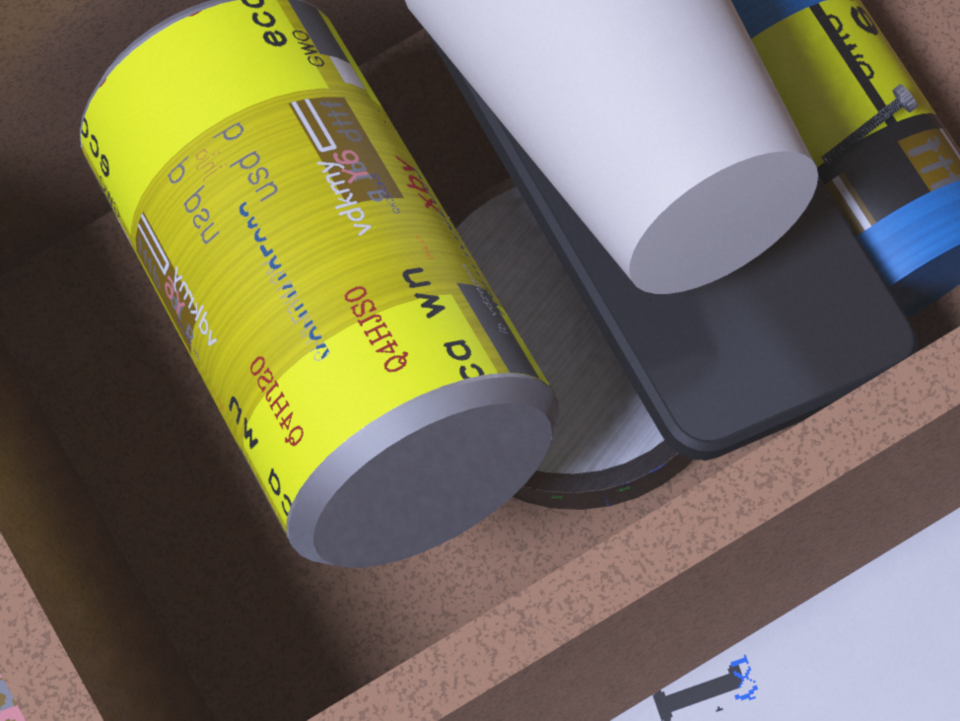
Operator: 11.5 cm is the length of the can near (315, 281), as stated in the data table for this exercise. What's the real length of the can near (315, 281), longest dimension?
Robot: 11.5 cm
